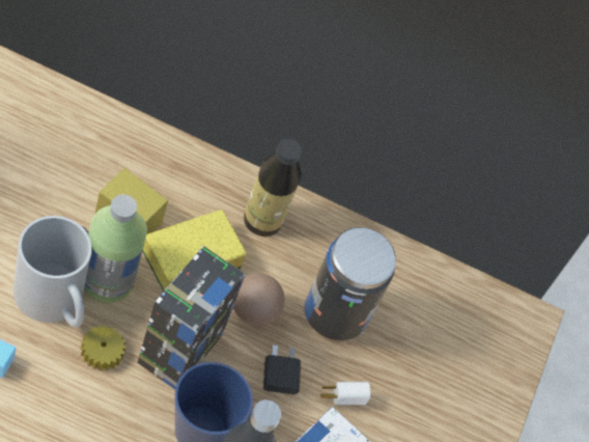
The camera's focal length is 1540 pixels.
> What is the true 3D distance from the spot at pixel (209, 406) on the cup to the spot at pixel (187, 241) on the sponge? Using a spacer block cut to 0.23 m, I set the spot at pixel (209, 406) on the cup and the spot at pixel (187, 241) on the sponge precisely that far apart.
0.23 m
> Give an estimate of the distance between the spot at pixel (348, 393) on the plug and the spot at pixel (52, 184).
0.5 m
